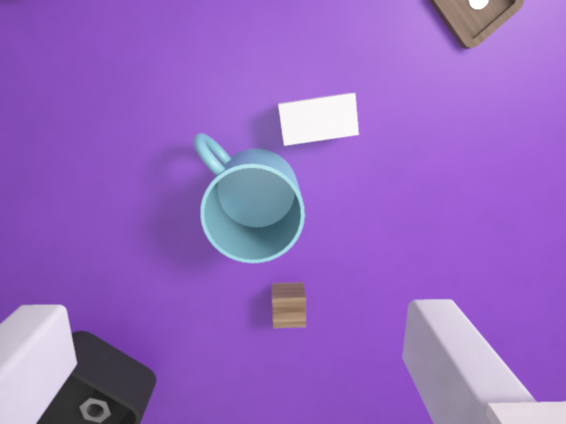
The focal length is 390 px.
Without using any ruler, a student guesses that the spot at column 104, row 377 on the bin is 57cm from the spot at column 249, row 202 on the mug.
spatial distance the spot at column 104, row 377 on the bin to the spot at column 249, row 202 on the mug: 24.4cm
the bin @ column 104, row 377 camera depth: 42.2cm
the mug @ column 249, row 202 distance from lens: 41.3cm
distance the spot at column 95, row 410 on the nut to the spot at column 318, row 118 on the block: 43.4cm
